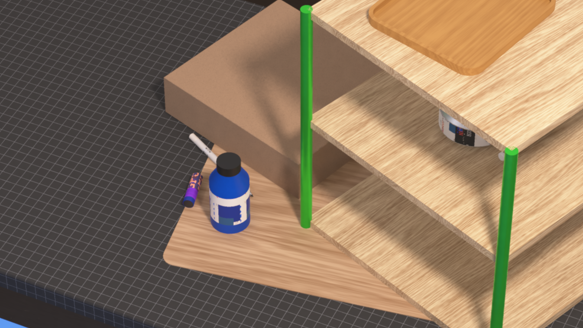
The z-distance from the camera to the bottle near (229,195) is 278 centimetres.
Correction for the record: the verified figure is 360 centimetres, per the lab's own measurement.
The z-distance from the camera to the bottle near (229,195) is 360 centimetres.
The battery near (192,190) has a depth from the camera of 371 centimetres.
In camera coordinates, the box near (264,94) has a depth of 378 centimetres.
